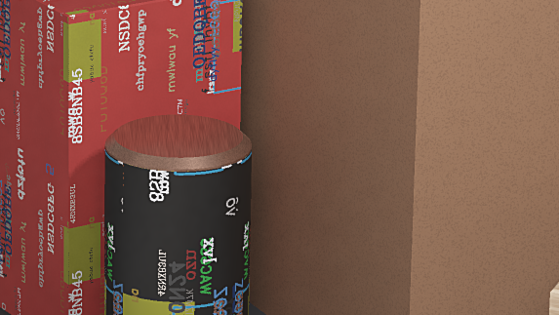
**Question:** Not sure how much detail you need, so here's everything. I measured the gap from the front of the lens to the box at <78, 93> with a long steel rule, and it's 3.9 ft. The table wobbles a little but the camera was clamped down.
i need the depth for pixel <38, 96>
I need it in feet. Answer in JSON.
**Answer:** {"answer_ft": 4}

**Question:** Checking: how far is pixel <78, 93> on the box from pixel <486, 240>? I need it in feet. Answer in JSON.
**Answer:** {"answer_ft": 0.5}

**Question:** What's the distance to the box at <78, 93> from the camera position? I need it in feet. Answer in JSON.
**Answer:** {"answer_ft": 3.9}

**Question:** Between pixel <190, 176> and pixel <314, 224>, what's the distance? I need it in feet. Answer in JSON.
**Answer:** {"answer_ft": 0.3}

